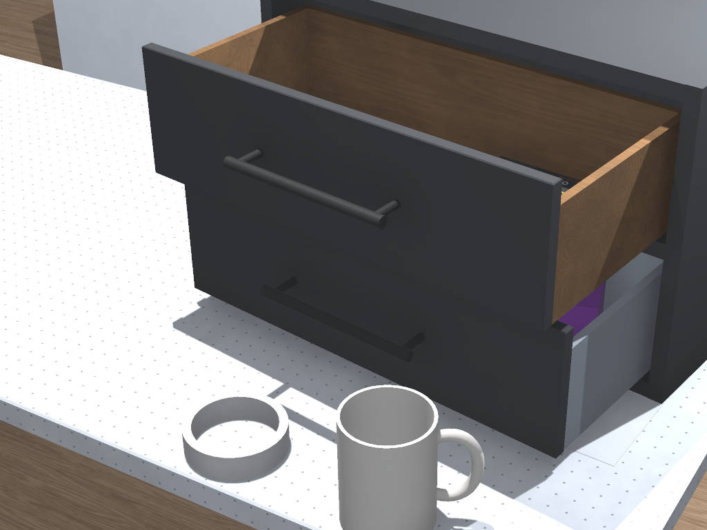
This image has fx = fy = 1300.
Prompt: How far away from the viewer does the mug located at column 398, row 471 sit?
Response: about 97.4 cm

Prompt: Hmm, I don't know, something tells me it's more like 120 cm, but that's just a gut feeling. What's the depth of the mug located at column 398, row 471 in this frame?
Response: about 97.4 cm

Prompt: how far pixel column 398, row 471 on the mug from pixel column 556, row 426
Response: about 16.1 cm

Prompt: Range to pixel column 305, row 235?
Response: about 116.8 cm

